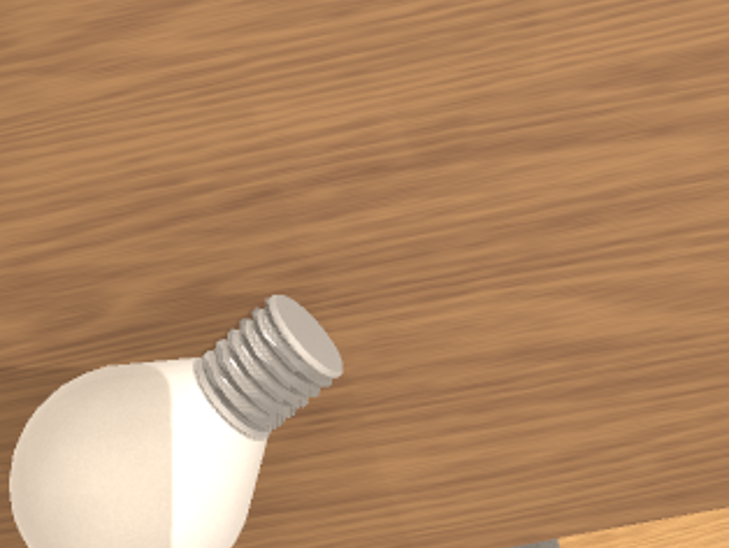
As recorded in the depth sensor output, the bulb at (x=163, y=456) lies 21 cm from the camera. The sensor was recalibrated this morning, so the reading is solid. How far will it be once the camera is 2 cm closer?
It works out to 19 cm.
